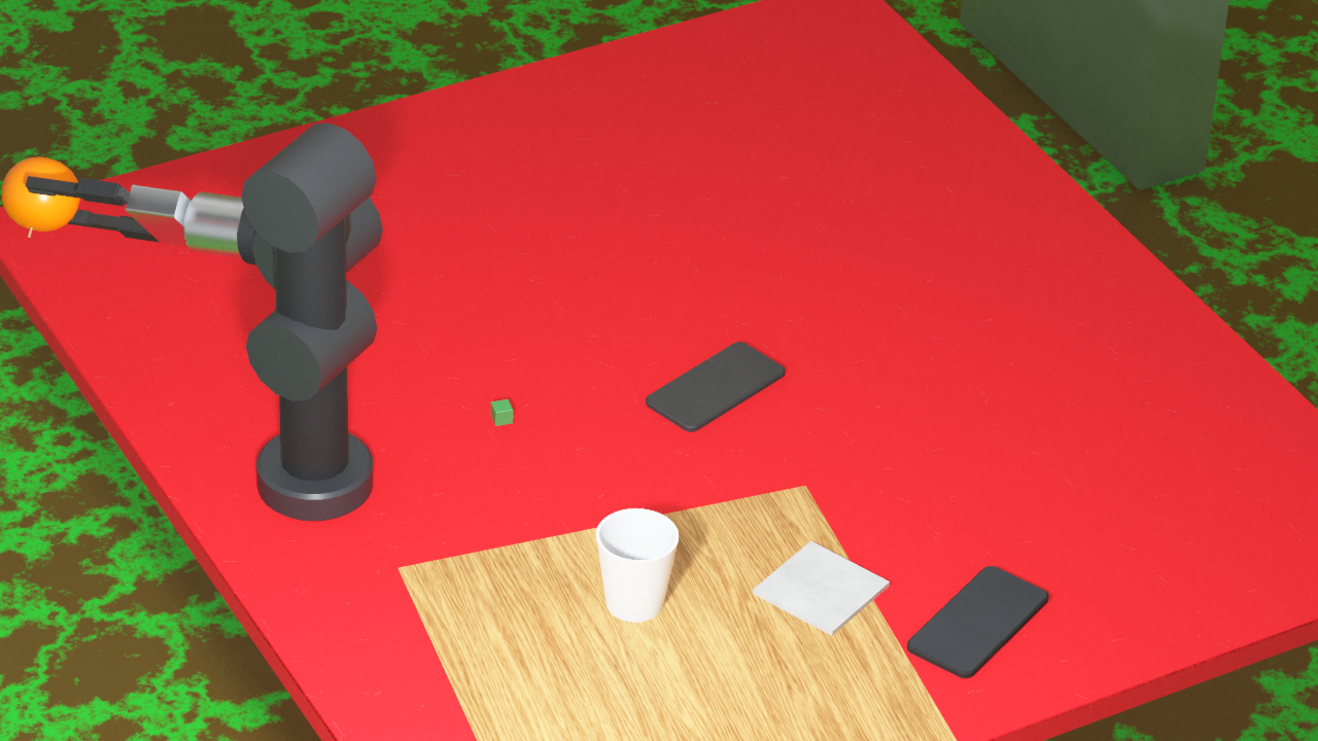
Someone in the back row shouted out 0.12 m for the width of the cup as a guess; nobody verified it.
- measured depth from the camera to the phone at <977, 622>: 3.91 m
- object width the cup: 0.07 m
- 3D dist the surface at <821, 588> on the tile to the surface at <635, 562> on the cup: 0.21 m
